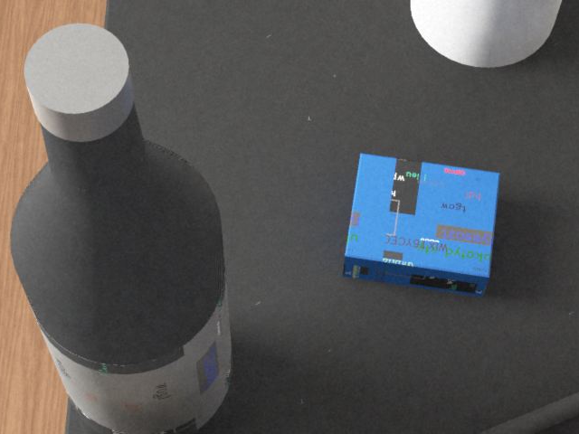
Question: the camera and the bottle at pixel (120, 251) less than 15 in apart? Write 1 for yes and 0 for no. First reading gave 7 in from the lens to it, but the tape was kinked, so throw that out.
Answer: 0.

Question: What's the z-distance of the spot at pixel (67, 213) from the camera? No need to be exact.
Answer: 18 in.

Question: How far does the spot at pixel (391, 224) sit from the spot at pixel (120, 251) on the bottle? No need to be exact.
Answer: 10 in.

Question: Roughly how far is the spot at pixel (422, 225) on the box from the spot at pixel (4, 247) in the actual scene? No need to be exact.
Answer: 45 in.

